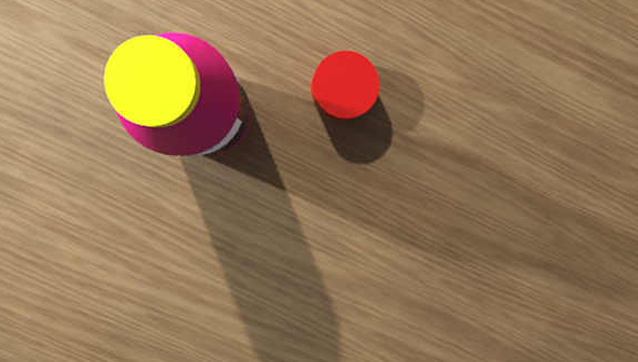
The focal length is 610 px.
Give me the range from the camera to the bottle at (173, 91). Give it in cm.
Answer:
Around 20.9cm
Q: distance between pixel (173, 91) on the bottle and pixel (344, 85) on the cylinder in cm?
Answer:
Around 15.7cm
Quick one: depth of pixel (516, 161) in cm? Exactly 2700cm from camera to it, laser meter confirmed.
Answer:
It looks closer to 38.4cm, so I'd double-check that 2700cm.
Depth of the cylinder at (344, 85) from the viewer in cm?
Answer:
Around 35.1cm
